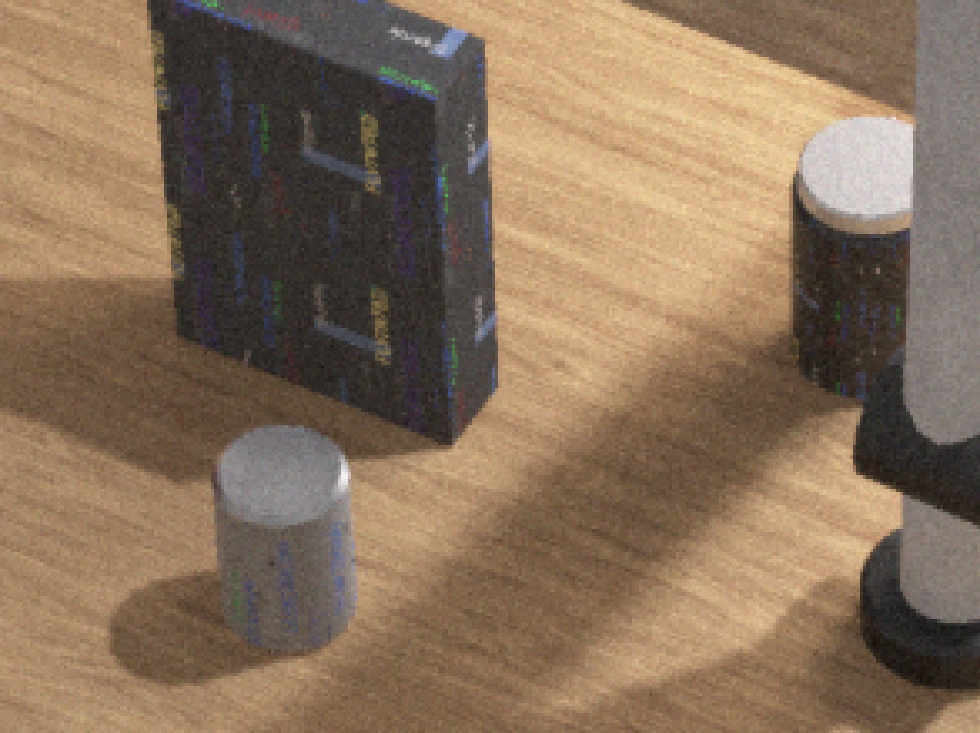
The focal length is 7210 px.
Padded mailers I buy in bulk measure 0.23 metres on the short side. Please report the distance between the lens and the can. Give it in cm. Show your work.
Actual size ≈ 12.4 cm
Edge pixels: (276, 426), (291, 649)
Size in the image = √((291 - 276)² + (649 - 426)²) = 224 px
Distance = focal length · actual size / size in the image = 7210 · 12.4 / 224 = 399.1 cm
